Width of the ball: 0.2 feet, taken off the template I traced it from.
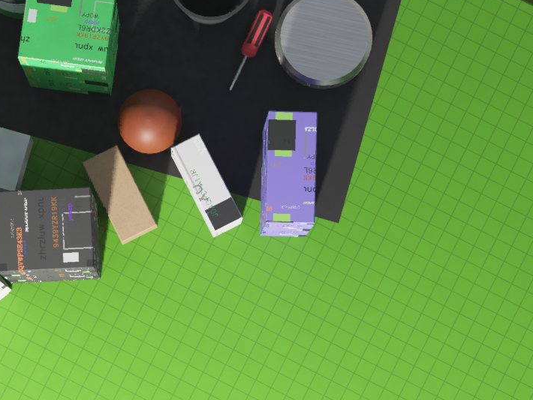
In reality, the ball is 0.2 feet wide.
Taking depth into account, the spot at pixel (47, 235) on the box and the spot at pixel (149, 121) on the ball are 0.7 feet apart.
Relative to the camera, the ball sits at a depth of 8.8 feet.
